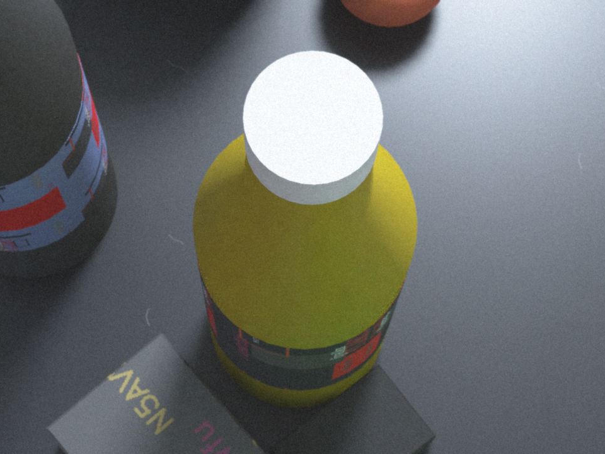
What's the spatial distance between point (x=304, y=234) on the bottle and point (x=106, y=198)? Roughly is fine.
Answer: The distance is about 18 centimetres.
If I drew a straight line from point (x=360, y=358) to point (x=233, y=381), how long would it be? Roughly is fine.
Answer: approx 8 centimetres
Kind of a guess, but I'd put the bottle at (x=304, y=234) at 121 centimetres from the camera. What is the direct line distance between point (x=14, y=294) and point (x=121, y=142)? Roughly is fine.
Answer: ~7 centimetres
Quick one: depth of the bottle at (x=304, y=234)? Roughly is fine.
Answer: 41 centimetres, roughly.
